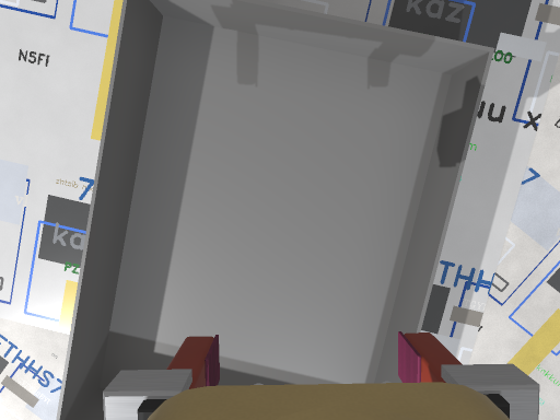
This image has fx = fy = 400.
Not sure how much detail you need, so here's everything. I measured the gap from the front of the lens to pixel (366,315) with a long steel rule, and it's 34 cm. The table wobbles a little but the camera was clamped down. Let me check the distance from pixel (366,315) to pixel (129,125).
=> Around 24.9 cm.
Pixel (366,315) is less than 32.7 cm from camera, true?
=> No.
